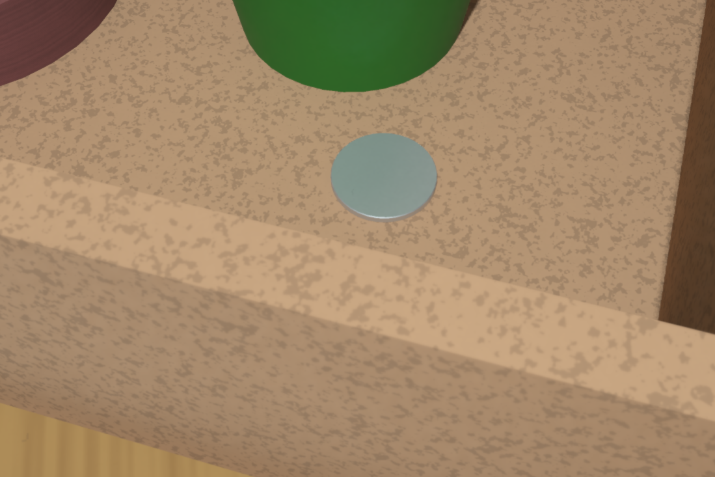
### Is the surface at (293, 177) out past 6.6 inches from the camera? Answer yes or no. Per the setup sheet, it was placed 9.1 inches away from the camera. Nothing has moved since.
yes

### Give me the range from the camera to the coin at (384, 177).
approximately 9 inches

